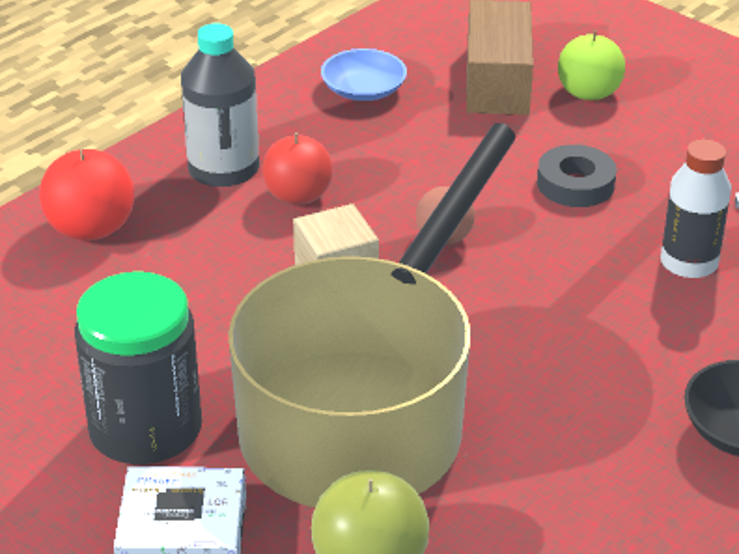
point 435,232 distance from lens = 49 in.
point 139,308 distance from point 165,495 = 5.1 in.
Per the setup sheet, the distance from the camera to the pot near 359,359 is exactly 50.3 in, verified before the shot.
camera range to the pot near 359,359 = 50.3 in.
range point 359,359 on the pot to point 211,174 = 10.5 in.
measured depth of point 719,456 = 47.3 in.
